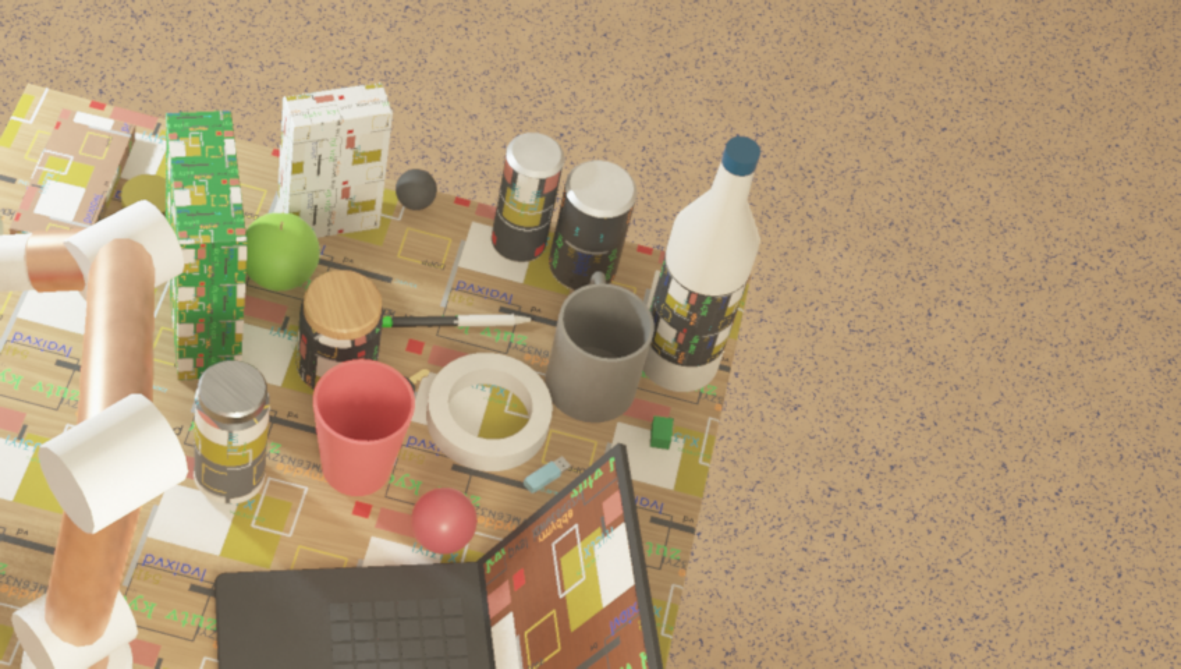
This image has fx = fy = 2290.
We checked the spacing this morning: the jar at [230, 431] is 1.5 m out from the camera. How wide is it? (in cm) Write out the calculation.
Depth: about 150.0 cm, as given
Opposite edges: (196, 431), (267, 433)
Size in the image = sqrt((267 - 196)^2 + (433 - 431)^2) = 71 px
Real size = depth * size in the image / focal length = 150.0 * 71 / 2290 = 4.7 cm
